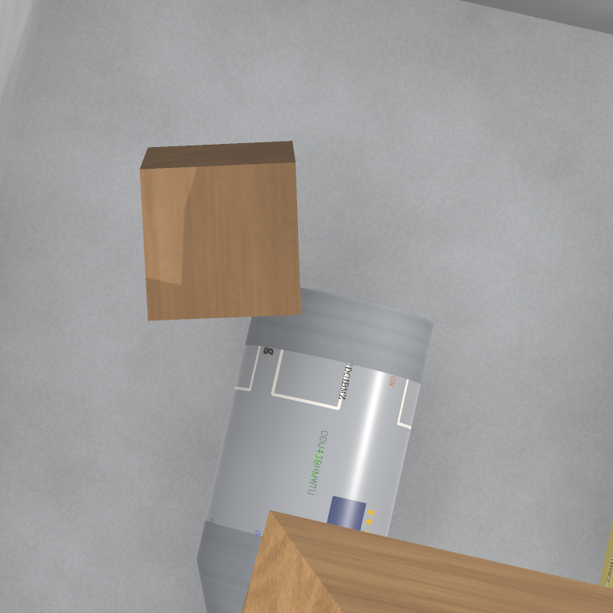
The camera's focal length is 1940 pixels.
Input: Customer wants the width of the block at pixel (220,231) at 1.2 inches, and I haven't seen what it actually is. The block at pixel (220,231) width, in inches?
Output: 1.3 inches
